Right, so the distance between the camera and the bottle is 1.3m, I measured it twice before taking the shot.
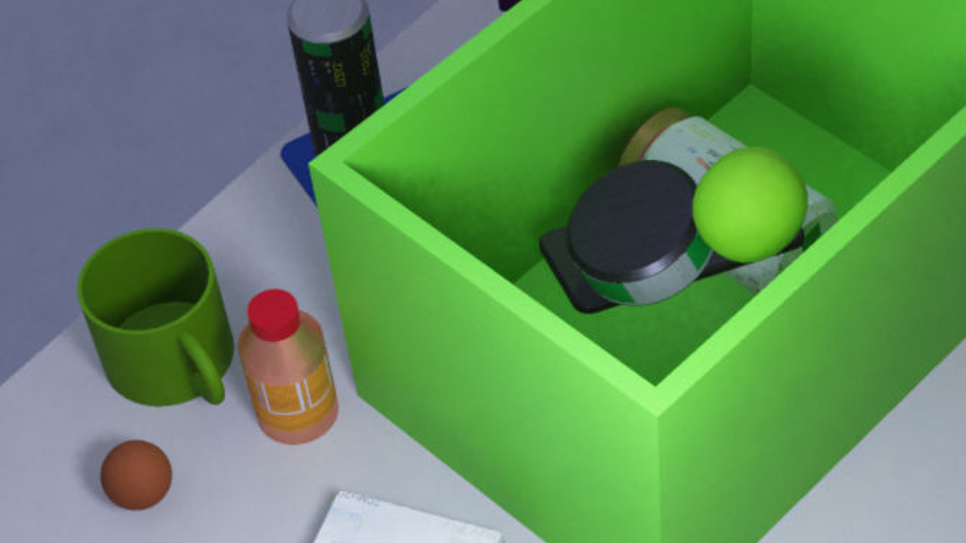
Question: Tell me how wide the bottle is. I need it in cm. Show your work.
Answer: Distance = 130.0 cm, as given
Endpoints: (246, 376), (327, 356)
Apparent size = sqrt((327 - 246)^2 + (376 - 356)^2) = 83 px
Focal length ≈ 2220 px
True size = distance * apparent size / focal length = 130.0 * 83 / 2220 = 4.9 cm
